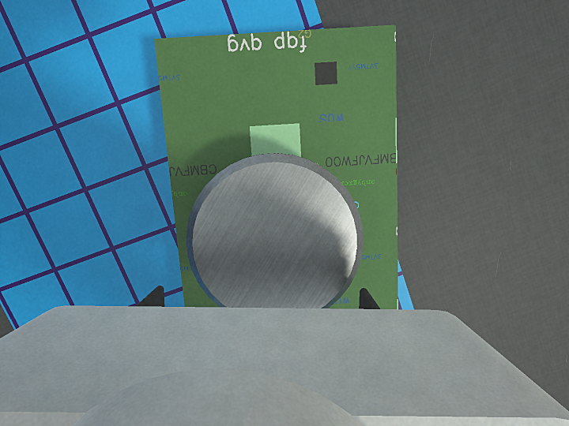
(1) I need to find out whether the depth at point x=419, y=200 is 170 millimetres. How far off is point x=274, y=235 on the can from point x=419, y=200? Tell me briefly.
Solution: ~120 millimetres
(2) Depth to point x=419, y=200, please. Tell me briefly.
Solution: Around 223 millimetres.
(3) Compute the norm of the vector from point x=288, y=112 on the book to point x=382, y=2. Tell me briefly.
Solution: Just about 98 millimetres.
